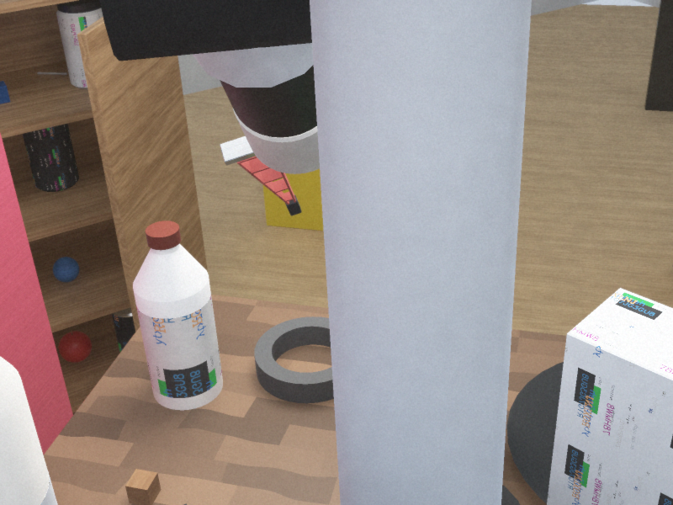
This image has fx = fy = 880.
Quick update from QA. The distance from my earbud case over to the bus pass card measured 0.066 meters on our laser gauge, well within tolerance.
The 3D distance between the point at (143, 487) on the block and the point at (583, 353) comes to 0.42 meters.
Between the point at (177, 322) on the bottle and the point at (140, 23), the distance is 0.46 meters.
